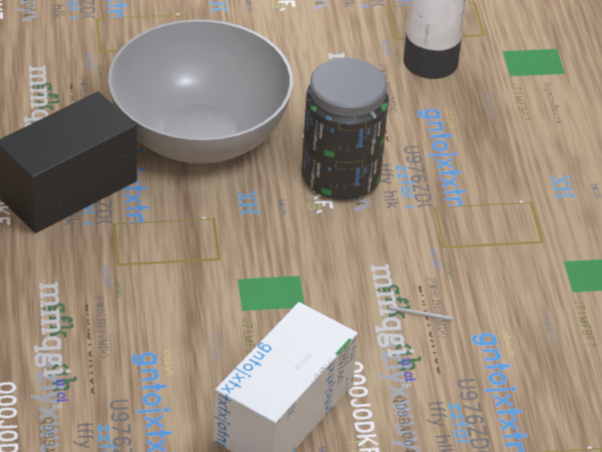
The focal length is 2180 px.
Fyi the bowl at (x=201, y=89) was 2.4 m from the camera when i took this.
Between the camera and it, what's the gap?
The camera is 2.4 m from the bowl at (x=201, y=89).
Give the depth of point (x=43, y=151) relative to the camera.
The depth is 2.21 m.
